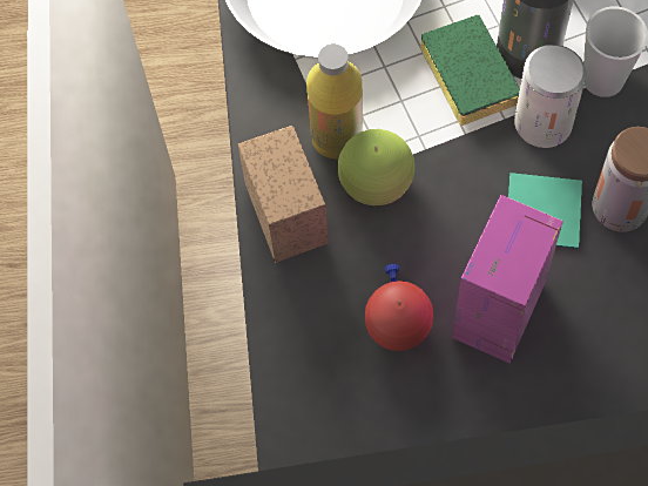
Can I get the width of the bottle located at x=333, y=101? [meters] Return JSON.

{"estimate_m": 0.06}

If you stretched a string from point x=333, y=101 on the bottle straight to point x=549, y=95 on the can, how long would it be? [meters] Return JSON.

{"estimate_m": 0.22}

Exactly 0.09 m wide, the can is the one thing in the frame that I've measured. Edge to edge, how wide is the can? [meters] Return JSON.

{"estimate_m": 0.09}

